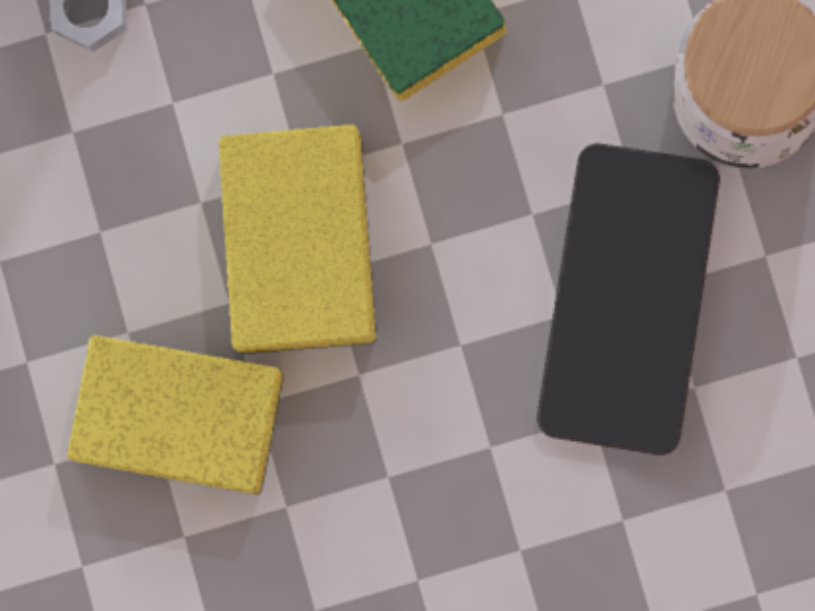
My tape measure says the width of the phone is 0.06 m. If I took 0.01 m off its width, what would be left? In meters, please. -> 0.05 m
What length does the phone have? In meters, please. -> about 0.12 m
